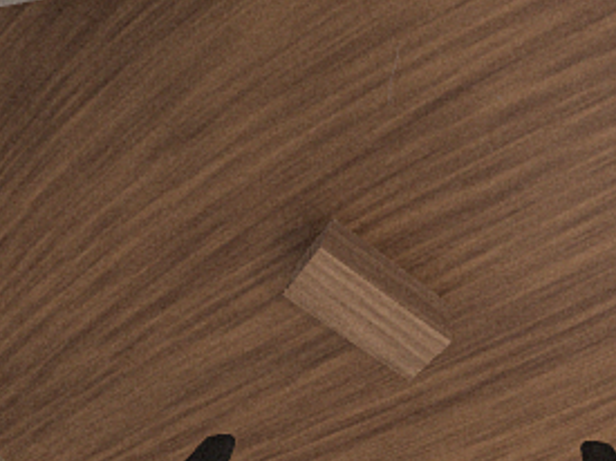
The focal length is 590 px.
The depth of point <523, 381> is 17.7 centimeters.
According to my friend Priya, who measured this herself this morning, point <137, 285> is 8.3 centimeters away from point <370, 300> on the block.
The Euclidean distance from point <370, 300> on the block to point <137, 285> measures 8.3 centimeters.
